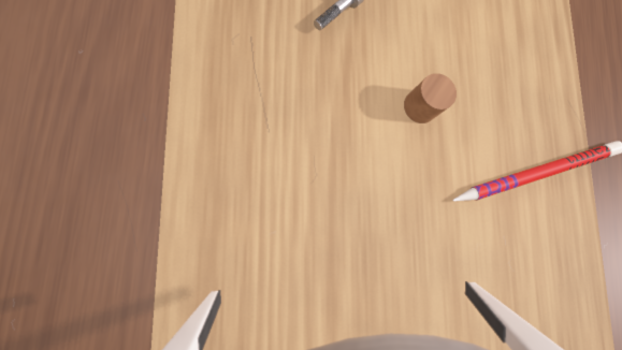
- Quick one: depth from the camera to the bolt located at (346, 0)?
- 236 mm
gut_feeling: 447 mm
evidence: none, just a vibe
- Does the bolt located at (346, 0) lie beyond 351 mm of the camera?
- no
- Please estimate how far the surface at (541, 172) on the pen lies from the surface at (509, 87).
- 50 mm
